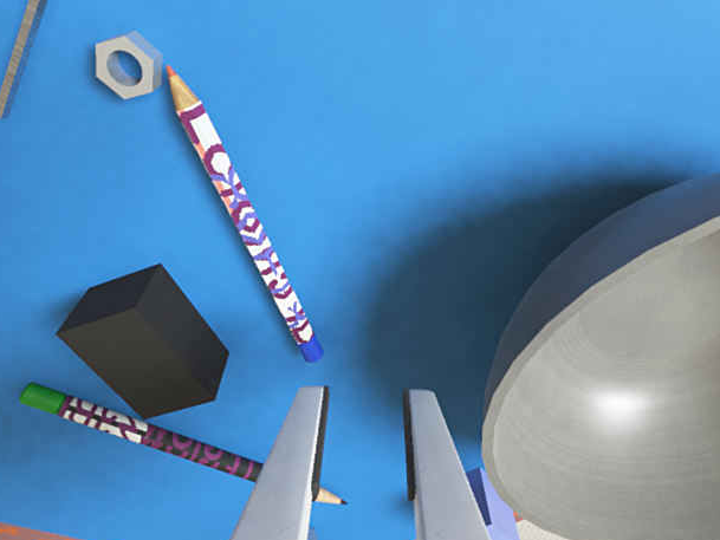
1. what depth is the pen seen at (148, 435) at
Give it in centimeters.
approximately 19.9 centimeters
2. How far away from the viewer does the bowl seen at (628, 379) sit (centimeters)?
approximately 18 centimeters
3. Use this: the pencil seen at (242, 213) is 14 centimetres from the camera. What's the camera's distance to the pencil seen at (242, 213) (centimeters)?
14 centimeters
